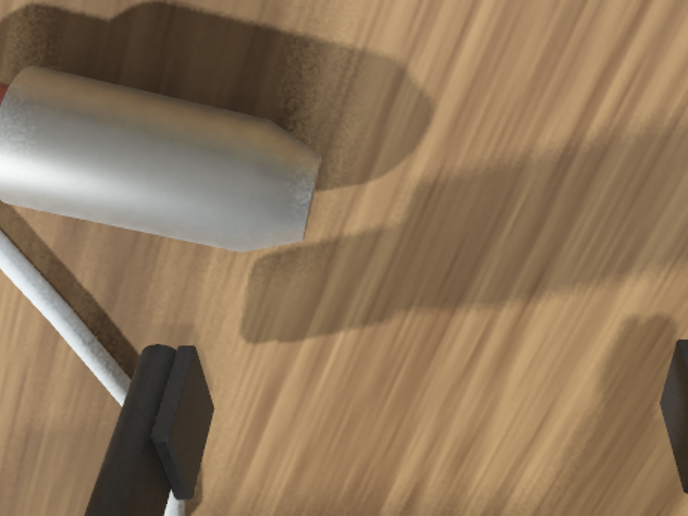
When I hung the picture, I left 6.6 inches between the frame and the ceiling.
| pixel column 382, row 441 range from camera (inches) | 5 |
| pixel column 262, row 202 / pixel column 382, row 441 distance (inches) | 2 |
